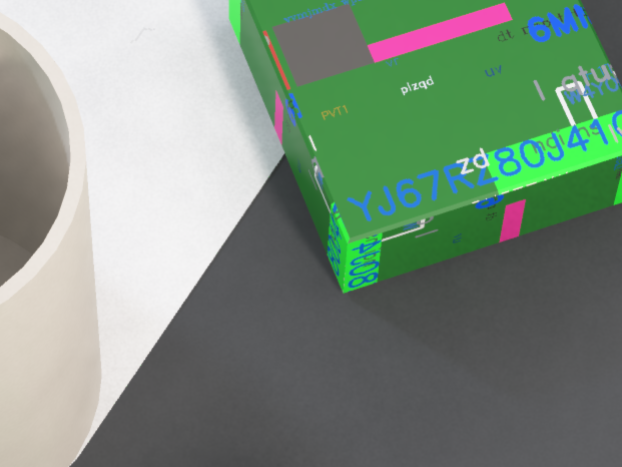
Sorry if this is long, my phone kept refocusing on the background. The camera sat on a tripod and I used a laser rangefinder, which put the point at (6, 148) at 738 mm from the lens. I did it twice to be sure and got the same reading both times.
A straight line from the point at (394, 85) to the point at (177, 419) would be 96 mm long.
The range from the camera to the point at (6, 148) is 738 mm.
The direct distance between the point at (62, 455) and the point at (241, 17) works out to 123 mm.
